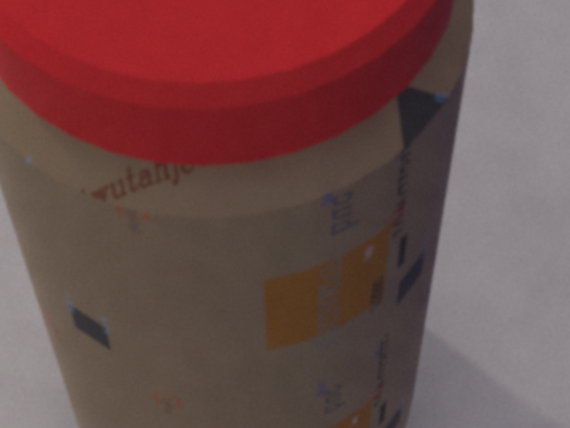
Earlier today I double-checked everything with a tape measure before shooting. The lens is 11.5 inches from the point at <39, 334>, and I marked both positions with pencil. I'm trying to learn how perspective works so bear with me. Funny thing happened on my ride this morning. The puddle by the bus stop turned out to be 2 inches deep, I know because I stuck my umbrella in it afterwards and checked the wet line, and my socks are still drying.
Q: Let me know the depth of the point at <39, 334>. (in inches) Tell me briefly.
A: 11.5 inches from the camera.
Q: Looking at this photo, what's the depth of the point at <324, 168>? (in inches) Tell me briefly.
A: 6.7 inches.
